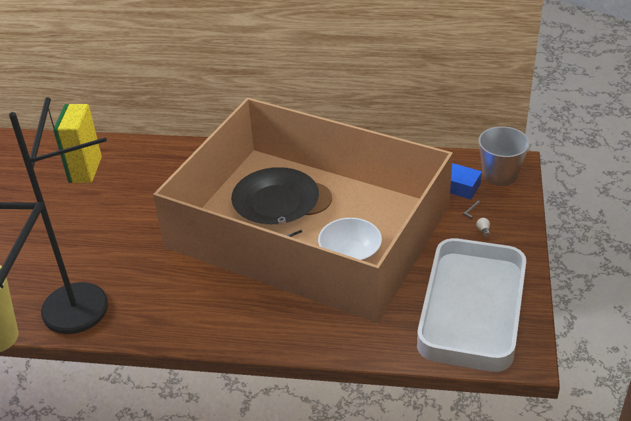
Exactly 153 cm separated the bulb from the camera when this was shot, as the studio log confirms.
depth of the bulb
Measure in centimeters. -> 153 cm
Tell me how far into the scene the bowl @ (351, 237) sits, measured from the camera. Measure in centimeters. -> 154 cm
